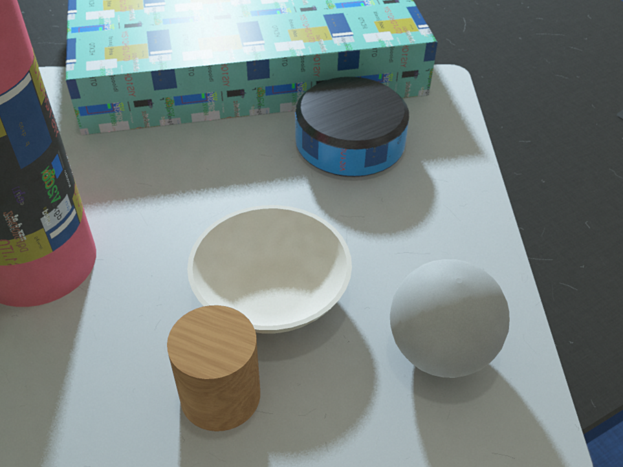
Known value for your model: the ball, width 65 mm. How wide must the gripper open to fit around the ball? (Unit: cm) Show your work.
Physical size = 6.5 cm (from the question)
No estimate is needed, so the answer is 6.5 cm.
